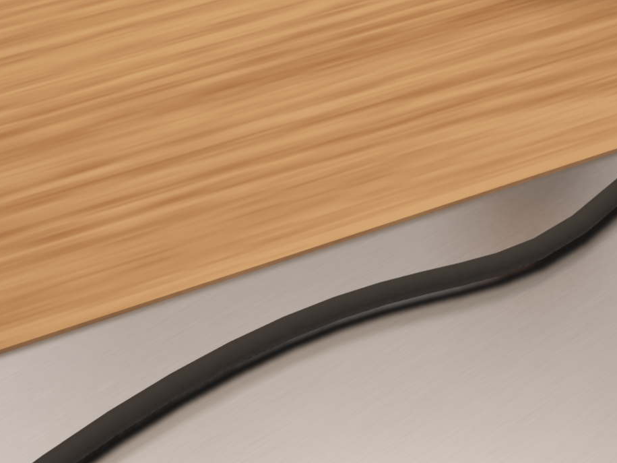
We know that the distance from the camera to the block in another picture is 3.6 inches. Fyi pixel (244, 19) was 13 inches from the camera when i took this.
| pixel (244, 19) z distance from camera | 13 inches |
